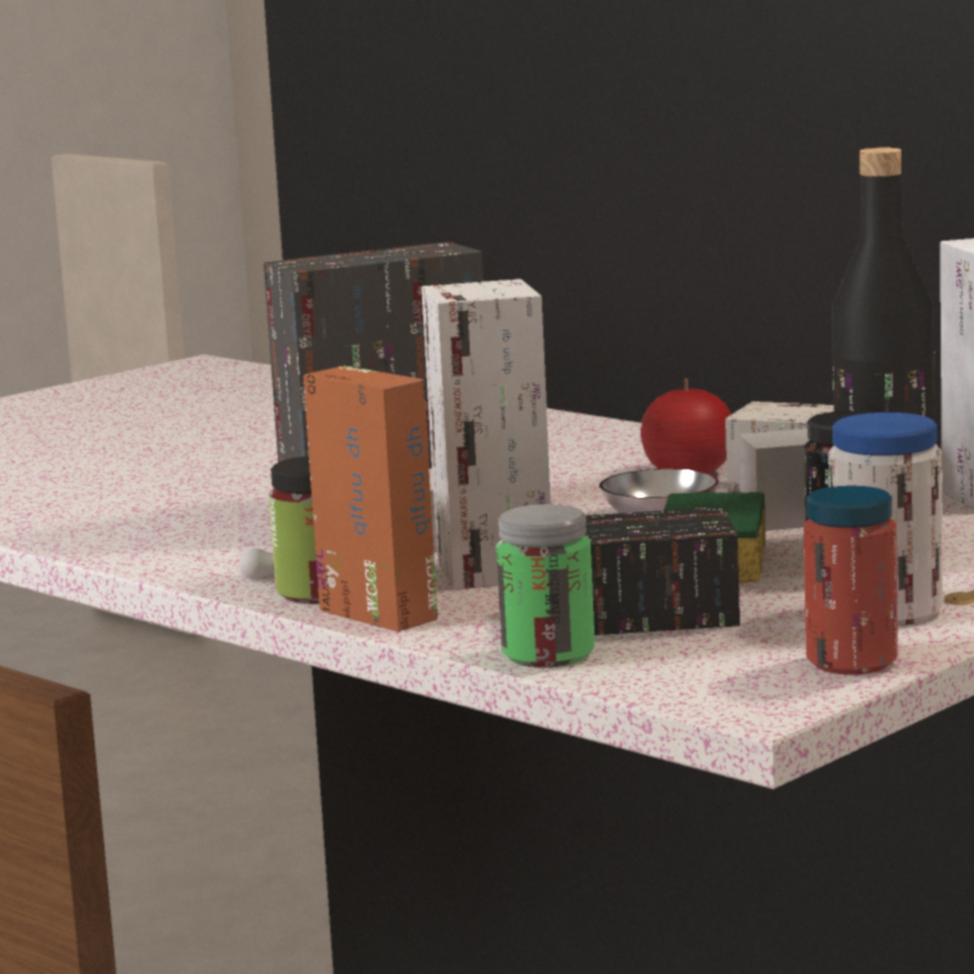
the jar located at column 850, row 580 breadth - 0.06 m.
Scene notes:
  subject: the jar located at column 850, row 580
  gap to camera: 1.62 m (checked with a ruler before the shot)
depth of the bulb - 1.89 m.
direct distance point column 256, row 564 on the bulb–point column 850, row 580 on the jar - 0.5 m.
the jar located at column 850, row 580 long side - 0.12 m.
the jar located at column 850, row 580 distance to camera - 1.62 m.
